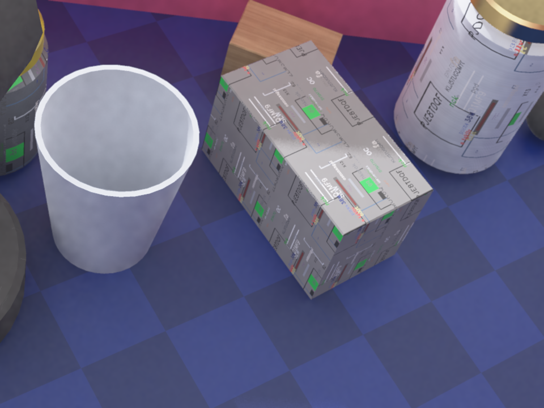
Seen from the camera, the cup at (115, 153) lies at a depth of 0.625 m.
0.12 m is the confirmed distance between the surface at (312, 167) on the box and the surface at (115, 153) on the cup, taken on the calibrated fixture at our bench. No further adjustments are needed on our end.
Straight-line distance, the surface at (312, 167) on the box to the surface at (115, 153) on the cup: 0.12 m.
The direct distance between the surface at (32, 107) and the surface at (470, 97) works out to 0.266 m.
